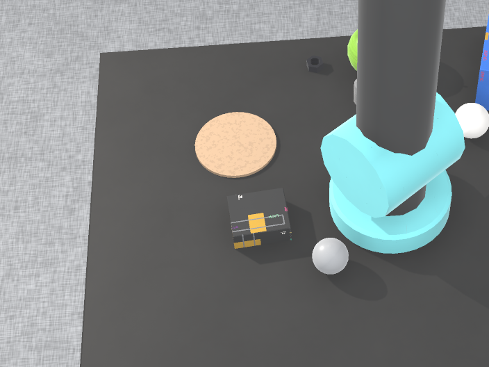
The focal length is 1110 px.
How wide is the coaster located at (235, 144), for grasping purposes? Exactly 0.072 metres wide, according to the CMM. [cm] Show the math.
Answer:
Actual size ~ 7.2 cm (your figure)
Answer: 7.2 cm
